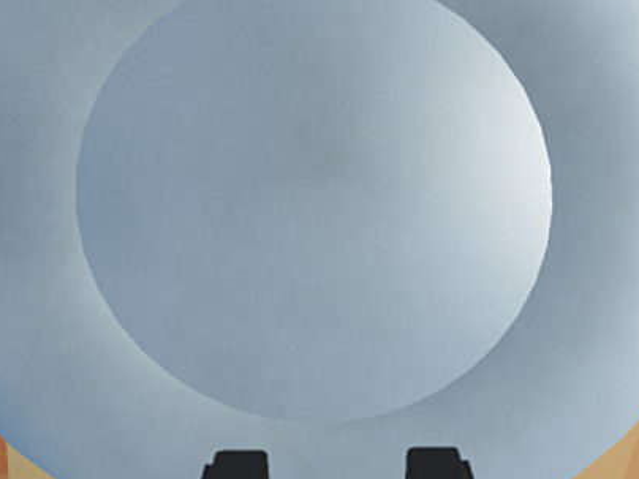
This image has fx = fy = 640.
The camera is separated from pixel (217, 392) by 8.1 in.
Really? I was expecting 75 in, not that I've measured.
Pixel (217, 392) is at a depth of 8.1 in.
